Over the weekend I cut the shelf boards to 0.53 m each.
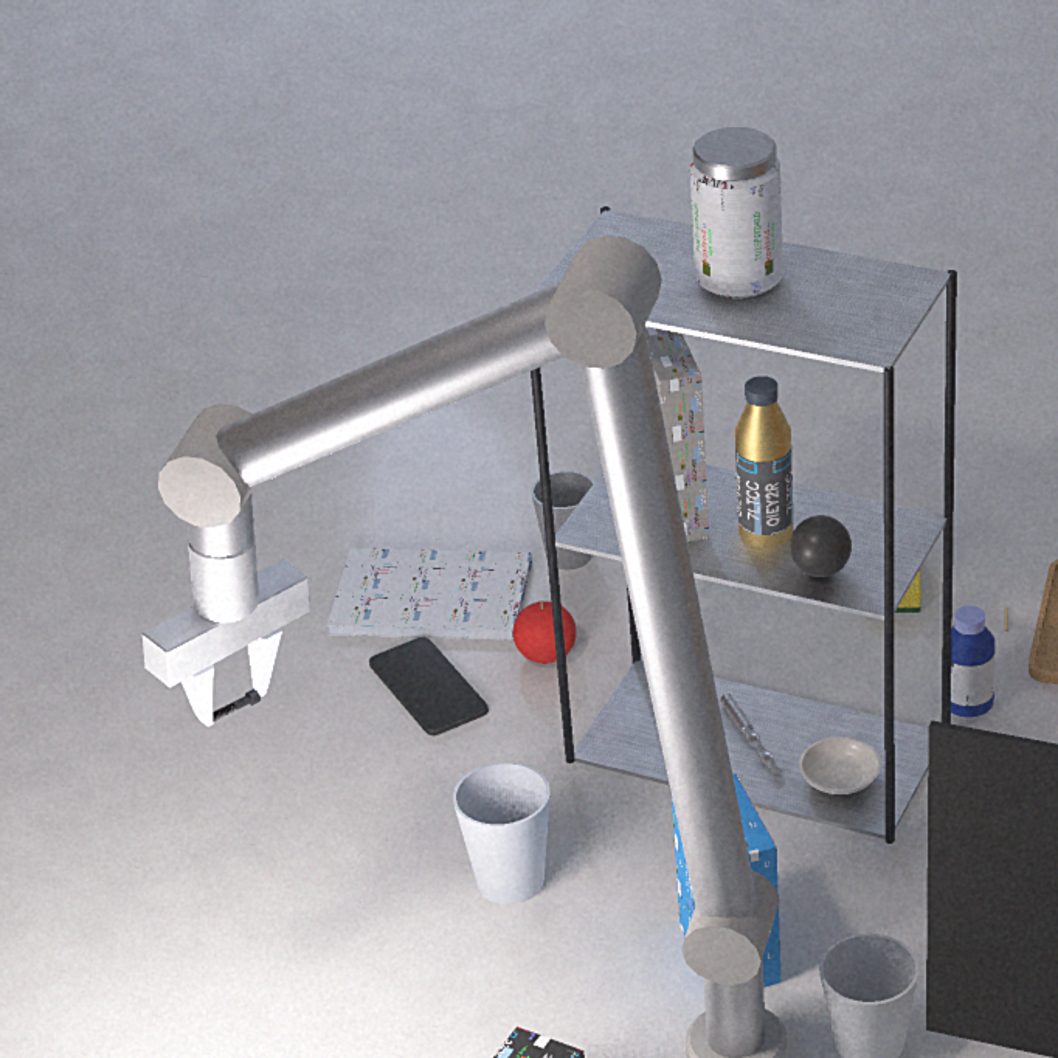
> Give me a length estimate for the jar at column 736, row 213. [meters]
around 0.15 m
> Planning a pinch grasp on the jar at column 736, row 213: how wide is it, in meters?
around 0.08 m
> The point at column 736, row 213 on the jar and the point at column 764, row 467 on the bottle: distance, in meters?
around 0.26 m
